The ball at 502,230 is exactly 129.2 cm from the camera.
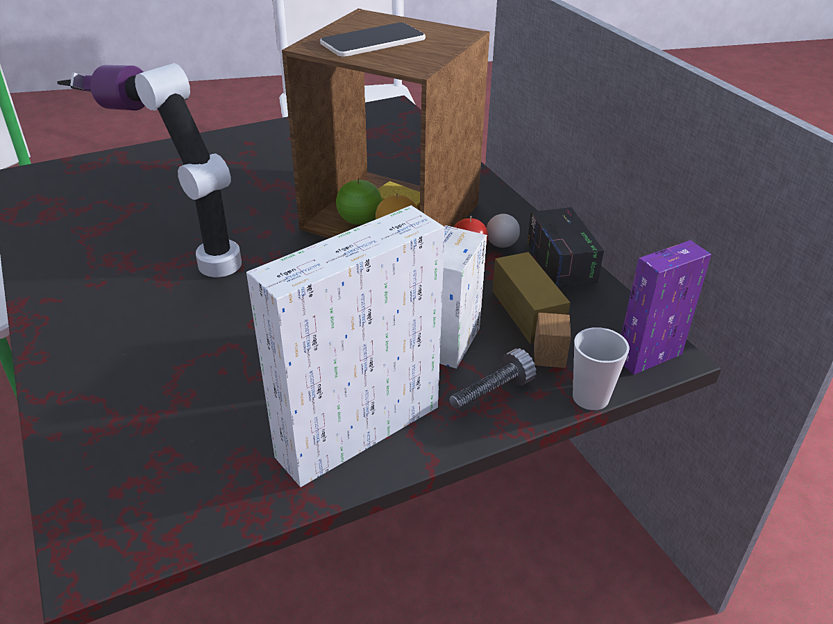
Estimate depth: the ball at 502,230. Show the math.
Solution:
Depth = 129.2 cm (from the question)
So the depth is 129.2 cm.
